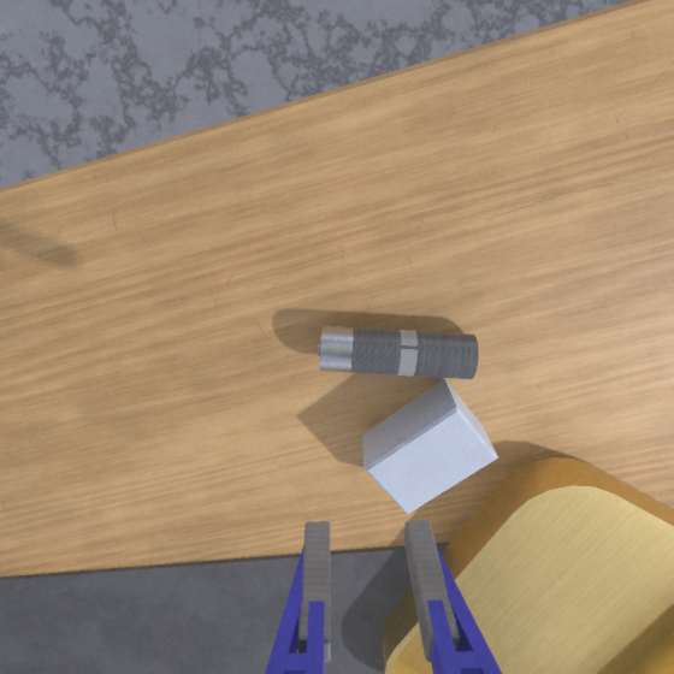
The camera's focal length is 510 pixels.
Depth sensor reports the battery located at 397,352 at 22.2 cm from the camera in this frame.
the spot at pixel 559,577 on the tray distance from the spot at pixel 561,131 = 23.4 cm
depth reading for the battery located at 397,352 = 22.2 cm
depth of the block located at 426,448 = 22.6 cm
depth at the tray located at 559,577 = 28.4 cm
